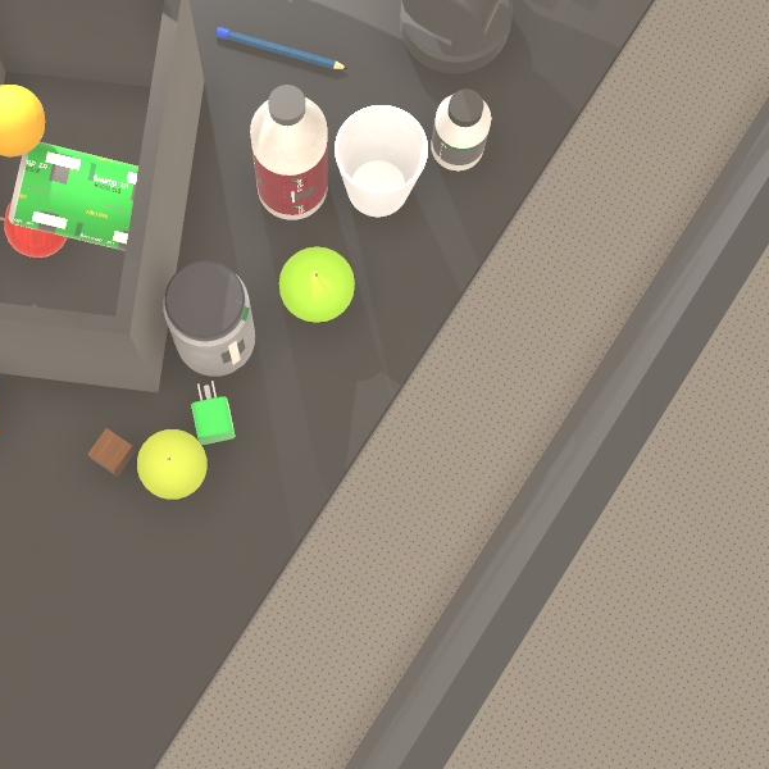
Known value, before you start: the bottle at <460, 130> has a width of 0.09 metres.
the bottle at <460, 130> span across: 0.09 metres
